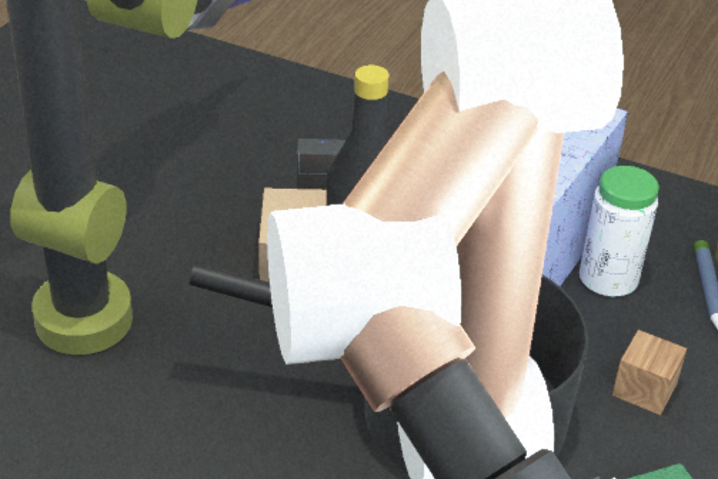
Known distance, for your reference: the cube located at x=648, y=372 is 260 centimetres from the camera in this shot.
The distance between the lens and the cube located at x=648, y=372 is 260 centimetres.
